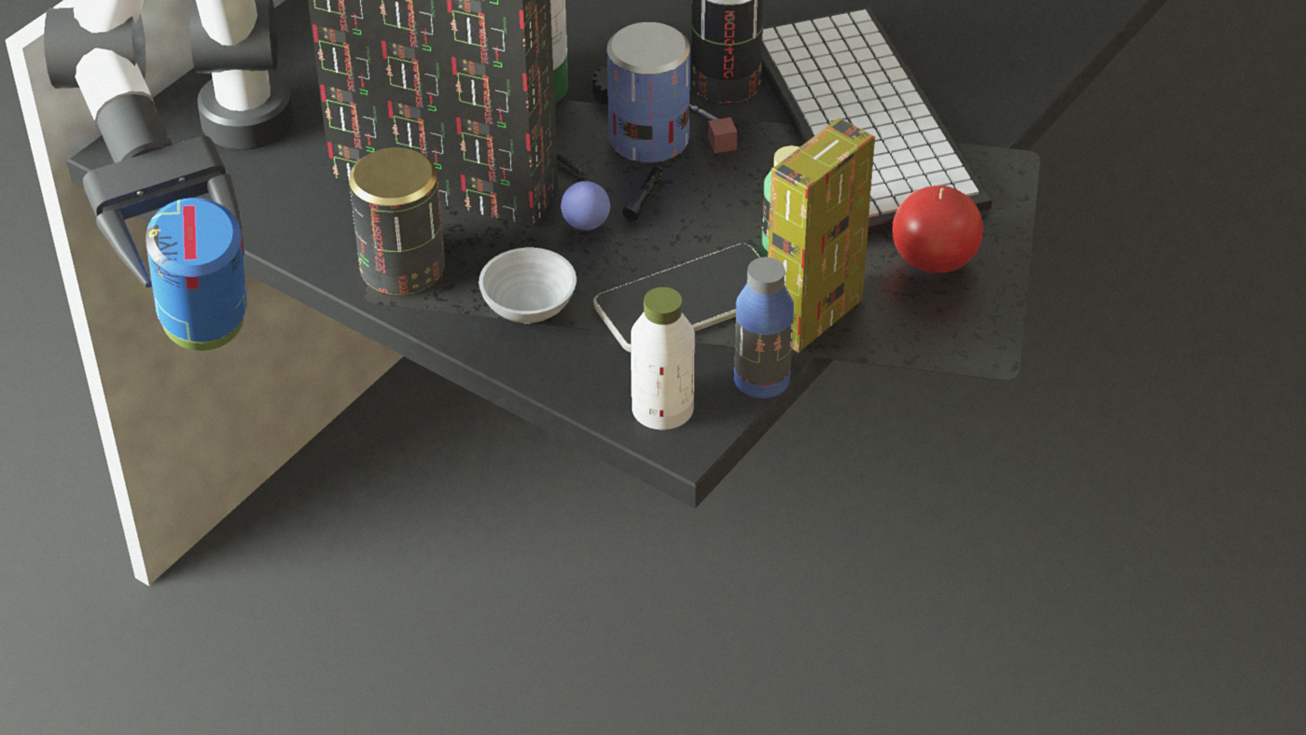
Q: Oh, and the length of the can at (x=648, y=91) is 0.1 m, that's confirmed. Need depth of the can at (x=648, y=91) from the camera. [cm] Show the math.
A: Actual span = 10.0 cm (your figure)
Edge pixels: (648, 22), (648, 162)
Span in pixels = 162 - 22 = 140 px
Focal length ≈ 2400 px
Depth = focal length · actual span / span in pixels = 2400 · 10.0 / 140 = 171.4 cm
